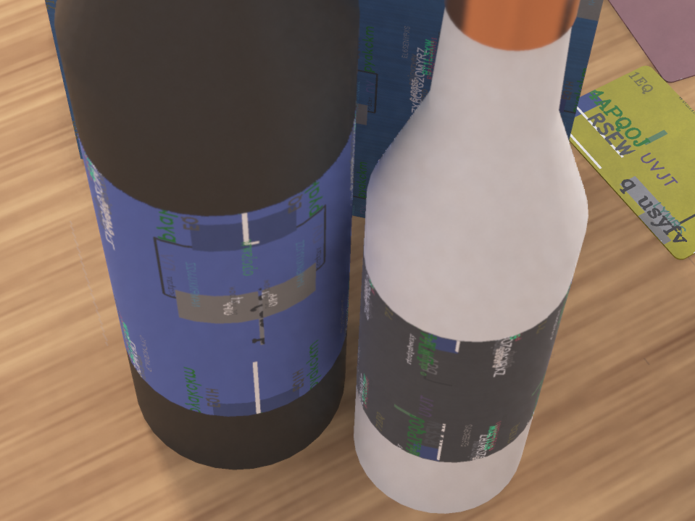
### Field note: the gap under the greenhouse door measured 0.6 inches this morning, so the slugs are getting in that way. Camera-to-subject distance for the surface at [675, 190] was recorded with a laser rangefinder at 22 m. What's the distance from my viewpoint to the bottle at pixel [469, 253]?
Around 13.7 inches

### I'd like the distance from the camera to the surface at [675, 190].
Roughly 21.5 inches. The 22 m figure must have the wrong number or unit.

